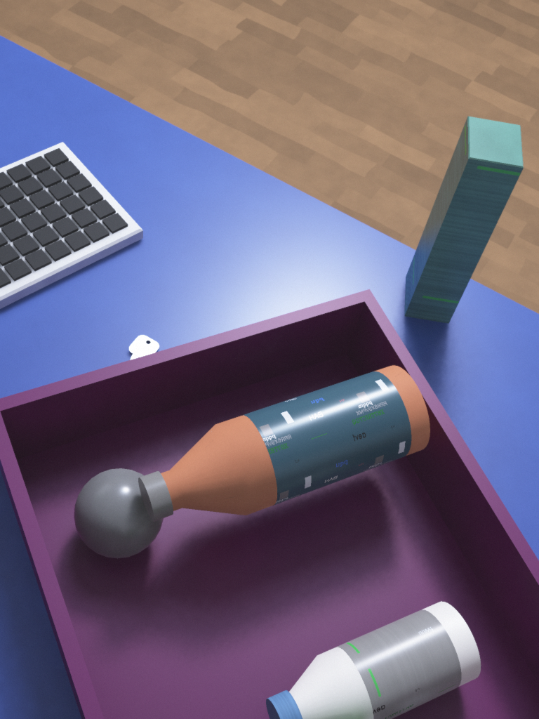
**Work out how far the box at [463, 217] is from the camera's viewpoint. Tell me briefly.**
Roughly 0.69 m.

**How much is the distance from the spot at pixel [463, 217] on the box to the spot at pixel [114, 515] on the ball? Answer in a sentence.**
I'd say 0.34 m.

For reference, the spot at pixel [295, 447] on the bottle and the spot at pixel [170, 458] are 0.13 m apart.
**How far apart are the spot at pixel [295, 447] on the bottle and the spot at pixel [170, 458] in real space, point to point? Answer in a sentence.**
It comes to 0.13 m.

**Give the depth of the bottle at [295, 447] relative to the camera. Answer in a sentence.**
That's 0.57 m.

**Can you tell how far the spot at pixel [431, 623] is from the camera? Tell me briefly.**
0.57 m.

